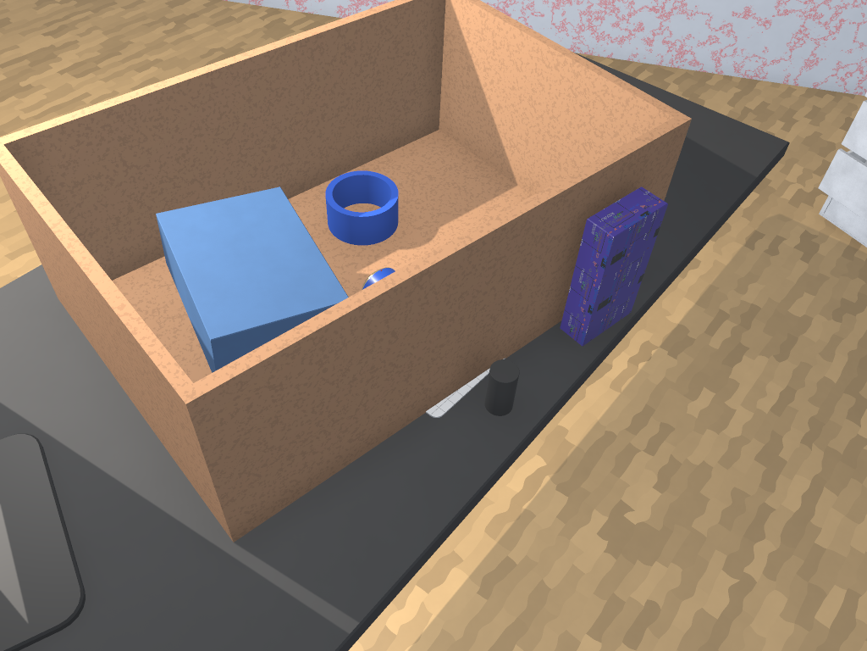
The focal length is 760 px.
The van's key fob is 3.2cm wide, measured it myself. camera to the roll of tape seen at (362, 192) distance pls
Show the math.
True span: about 9.0 cm
Endpoints: (327, 208), (398, 208)
Apparent span = 398 - 327 = 71 px
Distance from the camera = focal length * true span / apparent span = 760 * 9.0 / 71 = 96.3 cm
